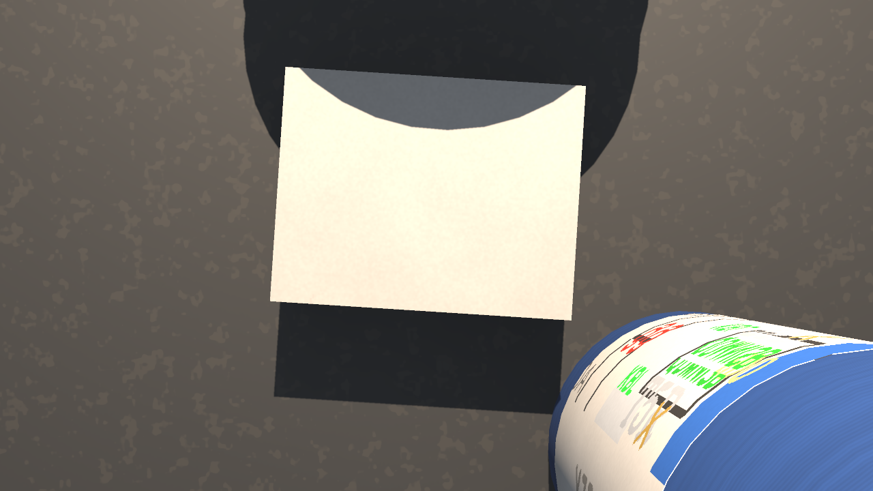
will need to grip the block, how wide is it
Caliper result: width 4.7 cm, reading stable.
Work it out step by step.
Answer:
True span ≈ 4.7 cm (given)
No estimate is needed, so the answer is 4.7 cm.
